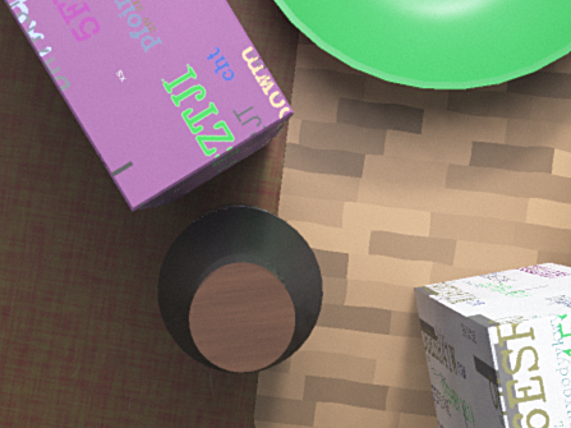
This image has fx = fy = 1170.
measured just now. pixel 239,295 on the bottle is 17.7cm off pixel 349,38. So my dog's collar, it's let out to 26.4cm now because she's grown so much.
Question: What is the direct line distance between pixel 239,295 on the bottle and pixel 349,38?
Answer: 17.7cm.

